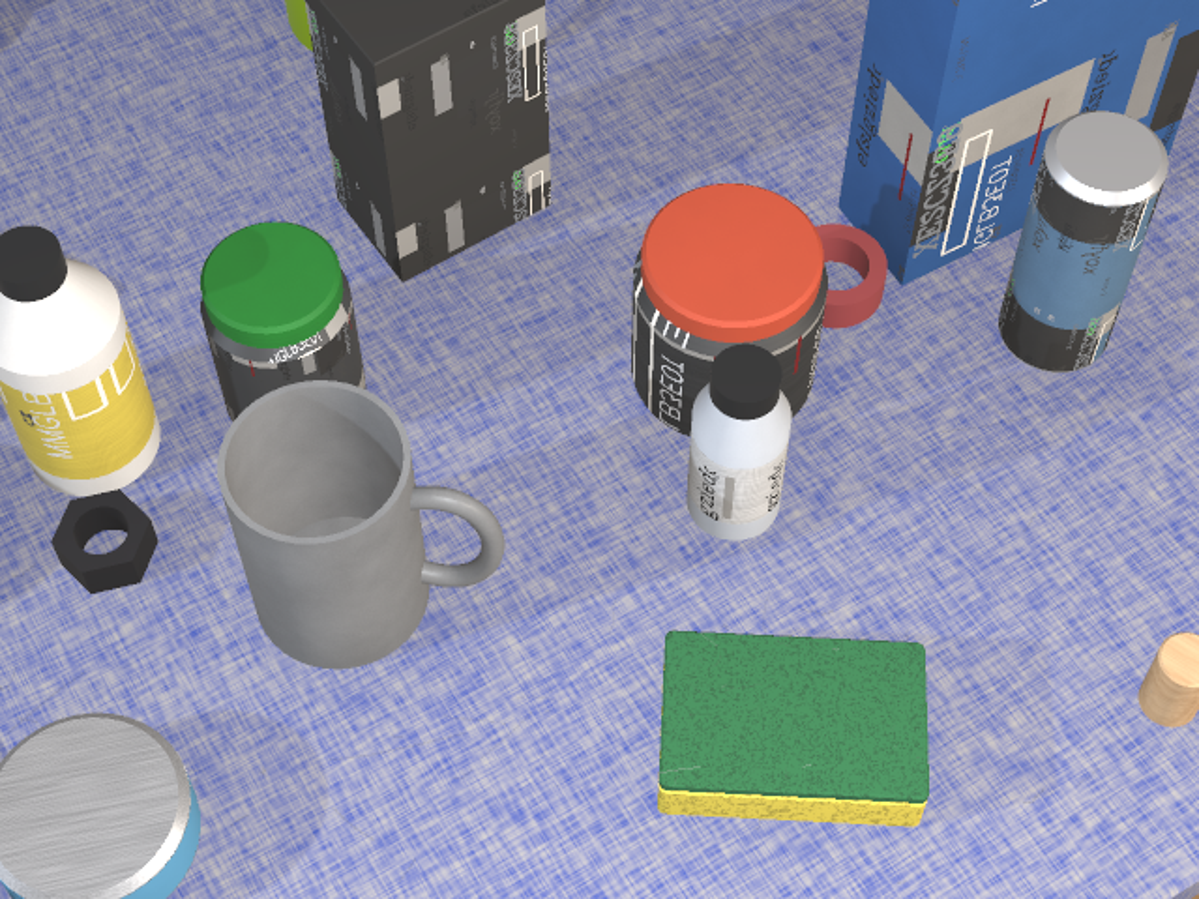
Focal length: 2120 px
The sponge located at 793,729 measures 7.6 cm across.
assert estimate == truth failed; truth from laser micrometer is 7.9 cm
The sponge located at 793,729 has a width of 7.9 cm.
